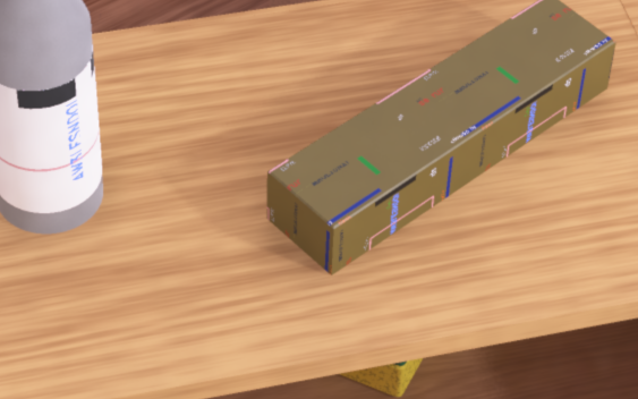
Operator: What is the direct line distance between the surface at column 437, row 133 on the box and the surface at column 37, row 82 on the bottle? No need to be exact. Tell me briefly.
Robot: Around 0.19 meters.
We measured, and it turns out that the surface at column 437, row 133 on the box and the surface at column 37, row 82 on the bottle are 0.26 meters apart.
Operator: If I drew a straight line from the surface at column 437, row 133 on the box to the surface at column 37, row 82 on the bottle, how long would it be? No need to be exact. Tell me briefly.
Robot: No need to estimate: it's 0.26 meters.
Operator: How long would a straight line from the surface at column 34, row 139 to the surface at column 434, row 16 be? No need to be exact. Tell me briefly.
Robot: It comes to 0.34 meters.
